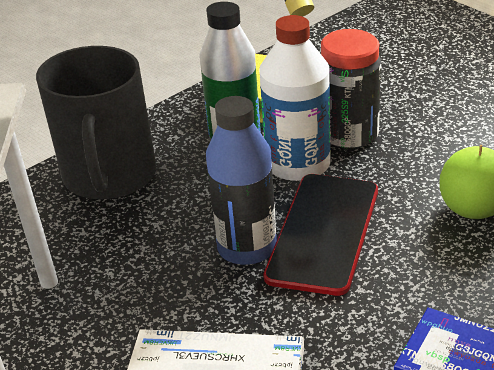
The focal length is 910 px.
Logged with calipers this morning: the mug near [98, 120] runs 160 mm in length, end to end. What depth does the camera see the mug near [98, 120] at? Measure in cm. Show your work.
Physical size = 16.0 cm (given)
Opposite edges: (81, 46), (118, 196)
Size in pixels = sqrt((118 - 81)^2 + (196 - 46)^2) = 154 px
Depth = focal length * physical size / size in pixels = 910 * 16.0 / 154 = 94.5 cm
